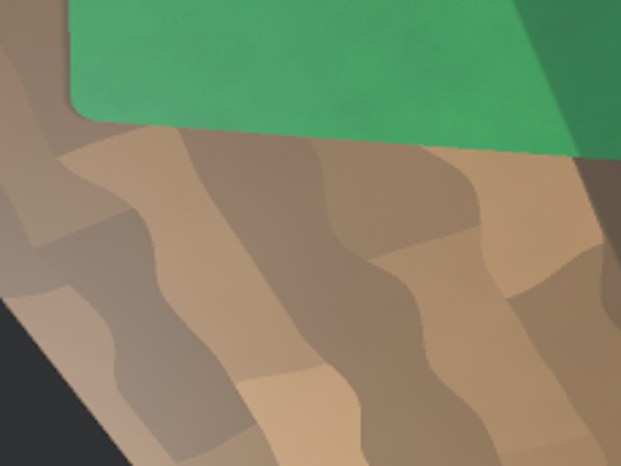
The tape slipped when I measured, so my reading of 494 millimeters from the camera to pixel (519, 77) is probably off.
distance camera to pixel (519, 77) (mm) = 423
